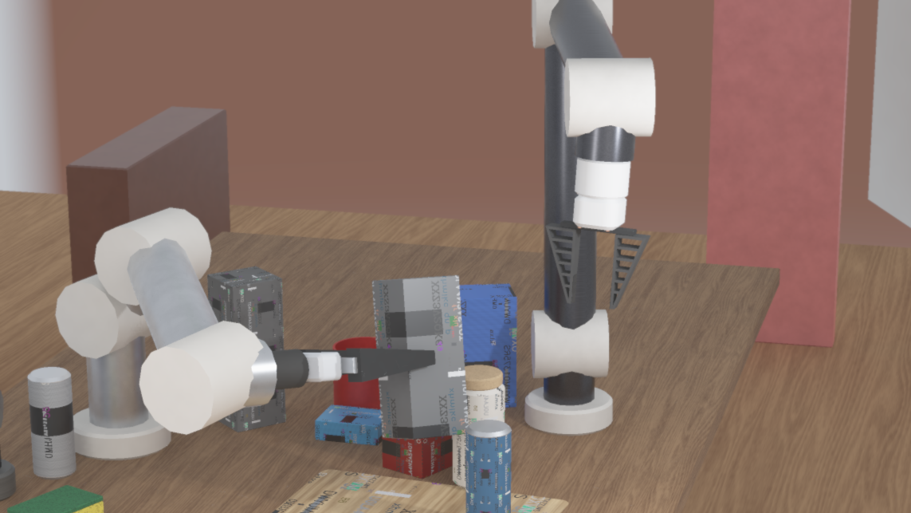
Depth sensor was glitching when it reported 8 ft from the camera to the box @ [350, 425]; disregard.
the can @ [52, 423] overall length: 0.5 ft.
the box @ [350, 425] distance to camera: 9.9 ft.
